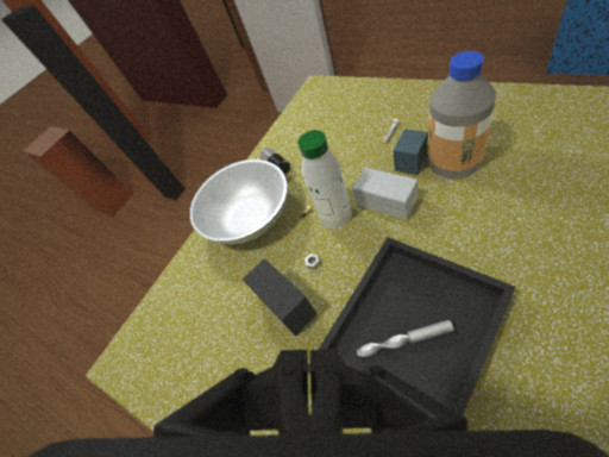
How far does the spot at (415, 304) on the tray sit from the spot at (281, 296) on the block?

140 millimetres

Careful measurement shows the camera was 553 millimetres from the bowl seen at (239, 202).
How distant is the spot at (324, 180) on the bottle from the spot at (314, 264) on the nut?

114 millimetres

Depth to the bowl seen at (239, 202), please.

553 millimetres

